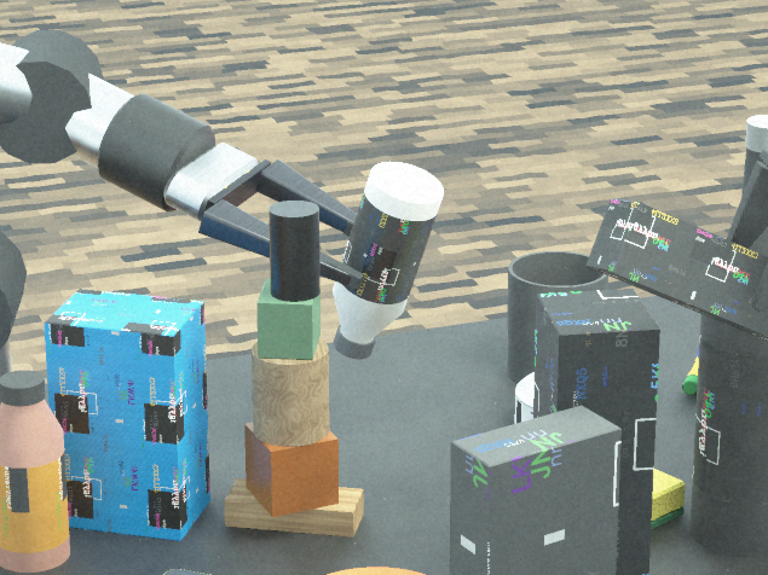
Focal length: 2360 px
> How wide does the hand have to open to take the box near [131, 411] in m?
0.11
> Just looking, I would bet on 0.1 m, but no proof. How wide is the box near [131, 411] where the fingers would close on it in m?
0.11
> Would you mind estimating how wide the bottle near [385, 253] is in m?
0.06
